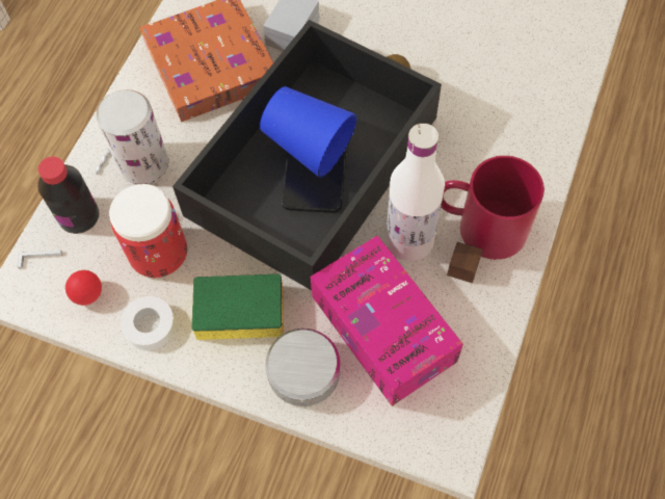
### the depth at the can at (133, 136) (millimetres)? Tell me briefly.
Approximately 1050 mm.

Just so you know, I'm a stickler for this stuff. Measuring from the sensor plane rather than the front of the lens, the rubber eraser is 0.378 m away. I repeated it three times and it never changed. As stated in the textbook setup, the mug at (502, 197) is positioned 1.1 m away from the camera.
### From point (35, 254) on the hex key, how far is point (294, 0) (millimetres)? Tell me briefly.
It comes to 483 mm.

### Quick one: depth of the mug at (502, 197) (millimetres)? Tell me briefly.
According to the information above, 1100 mm.

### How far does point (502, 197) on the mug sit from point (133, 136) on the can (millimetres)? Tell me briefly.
I get 453 mm.

